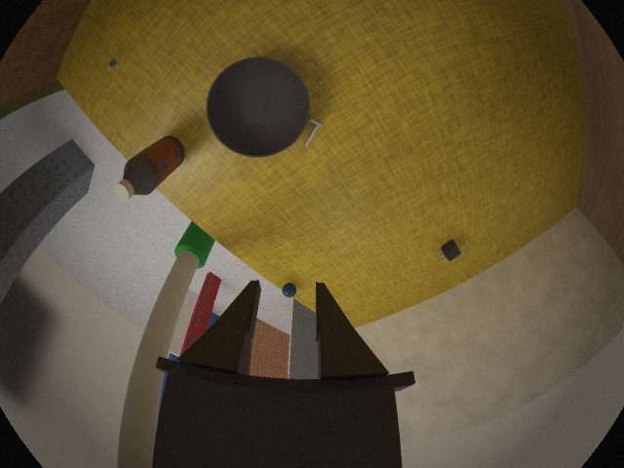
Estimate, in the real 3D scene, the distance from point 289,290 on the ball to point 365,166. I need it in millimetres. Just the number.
362

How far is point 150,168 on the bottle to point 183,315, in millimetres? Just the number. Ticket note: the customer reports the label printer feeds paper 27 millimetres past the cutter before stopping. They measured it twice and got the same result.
2037

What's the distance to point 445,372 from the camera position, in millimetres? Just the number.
478

